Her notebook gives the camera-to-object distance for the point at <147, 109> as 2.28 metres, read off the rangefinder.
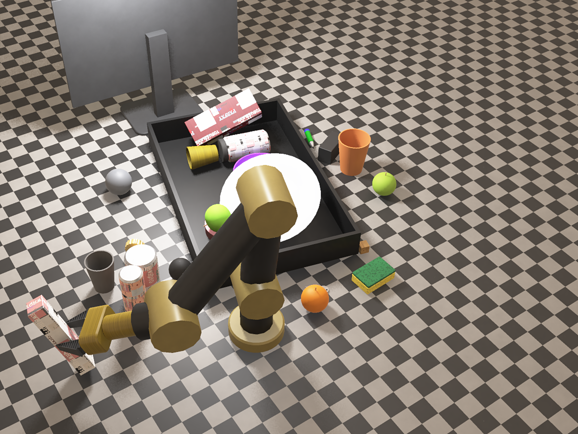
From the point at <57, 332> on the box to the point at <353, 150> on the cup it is 0.92 metres.
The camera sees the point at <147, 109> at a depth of 2.28 metres.
